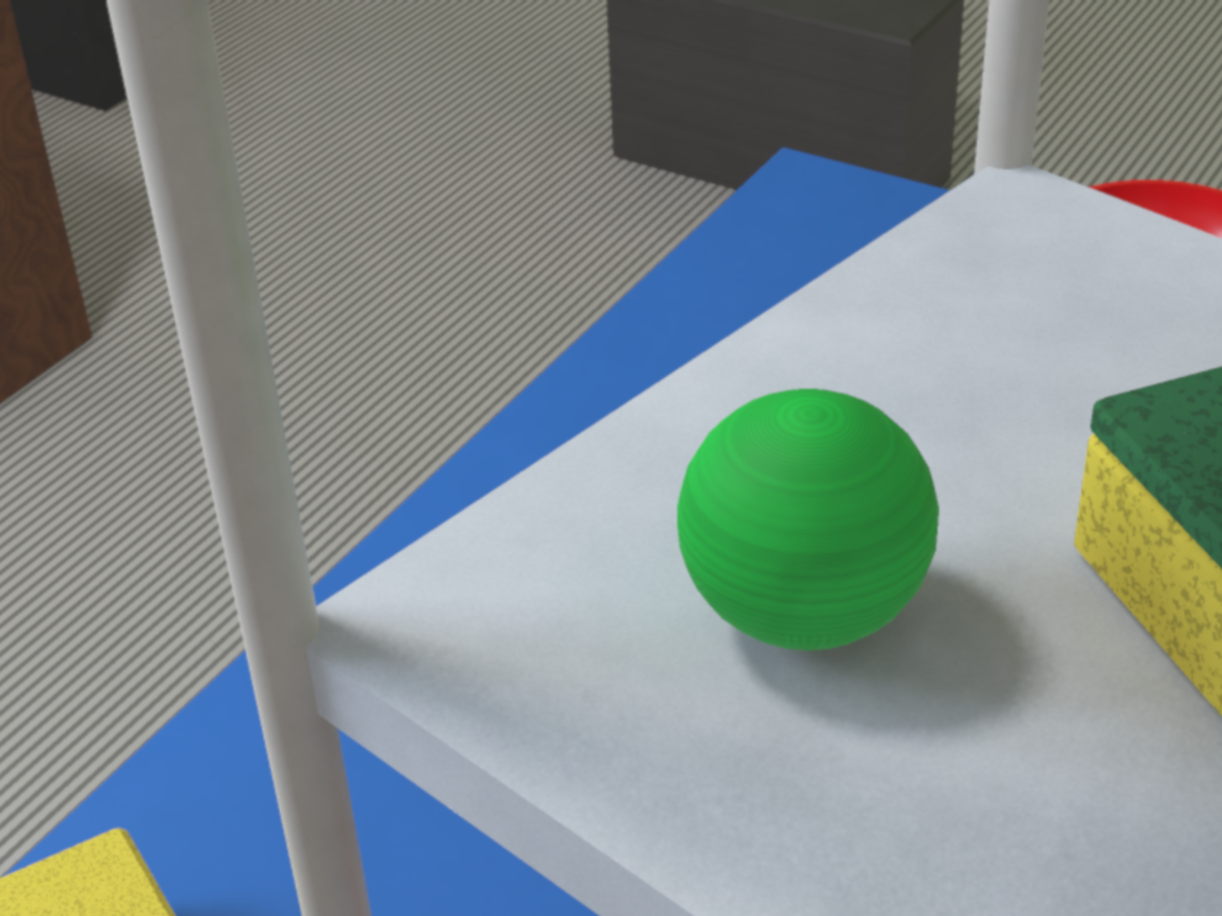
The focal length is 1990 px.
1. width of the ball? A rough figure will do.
Looks like 4 centimetres.
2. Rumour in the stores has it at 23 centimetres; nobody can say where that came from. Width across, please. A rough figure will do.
Maybe 4 centimetres.
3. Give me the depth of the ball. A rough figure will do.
It's 30 centimetres away.
